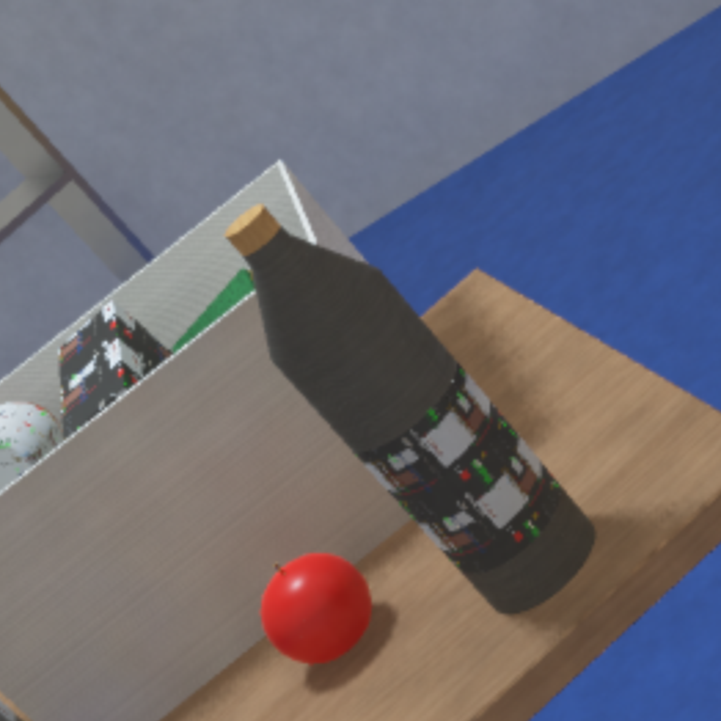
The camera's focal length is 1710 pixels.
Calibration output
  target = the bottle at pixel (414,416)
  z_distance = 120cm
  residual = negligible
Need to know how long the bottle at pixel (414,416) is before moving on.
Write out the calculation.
Distance = 120.0 cm (given)
Edge pixels: (241, 215), (557, 589)
Apparent span = √((557 − 241)² + (589 − 215)²) = 490 px
Physical span = distance × apparent span / focal length = 120.0 × 490 / 1710 = 34.4 cm
